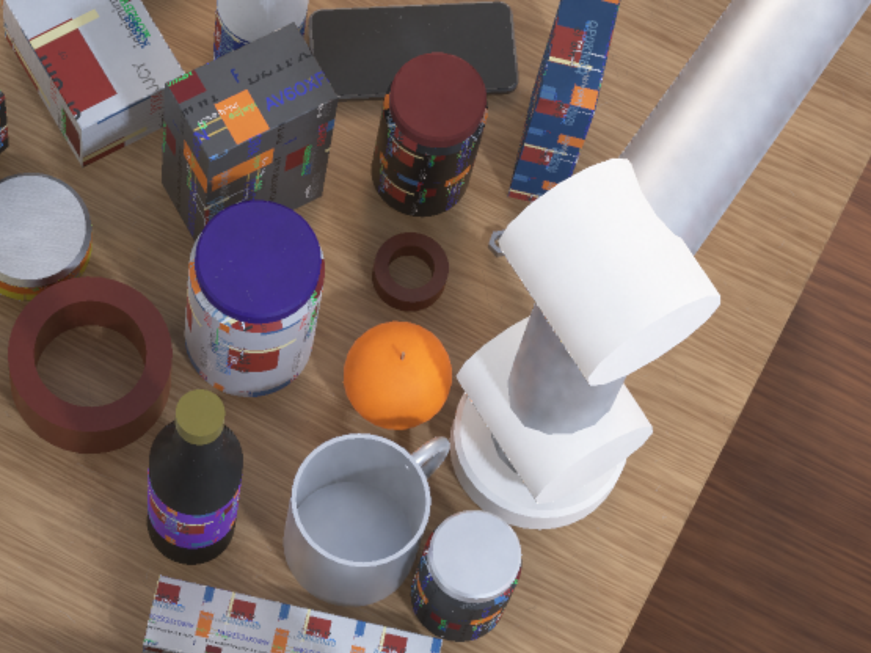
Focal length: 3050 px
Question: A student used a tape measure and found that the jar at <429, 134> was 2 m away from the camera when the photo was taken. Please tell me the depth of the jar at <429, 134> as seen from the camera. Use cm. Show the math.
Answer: Distance ~ 200.0 cm (given)
There's nothing to calculate: the depth is 200.0 cm.
